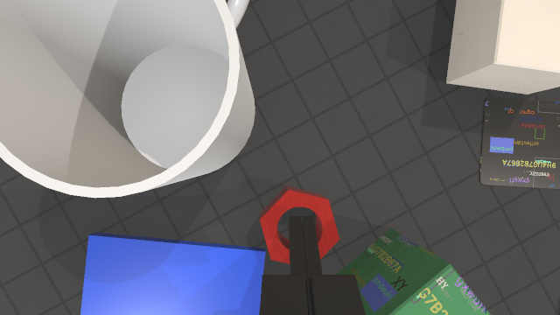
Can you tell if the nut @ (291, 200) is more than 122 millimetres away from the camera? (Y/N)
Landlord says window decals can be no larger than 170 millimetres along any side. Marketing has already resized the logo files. Y
